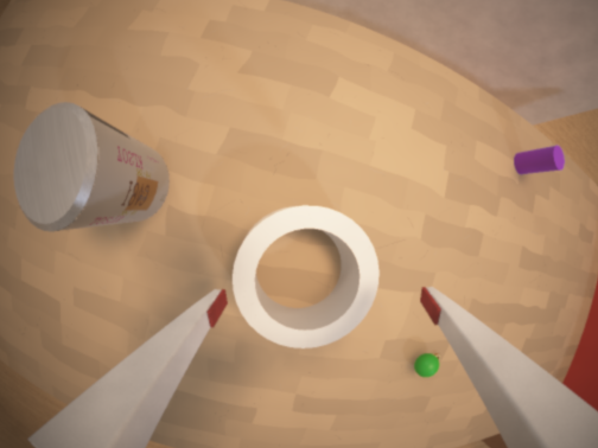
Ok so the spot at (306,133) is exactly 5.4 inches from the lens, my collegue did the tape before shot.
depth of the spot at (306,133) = 5.4 inches.
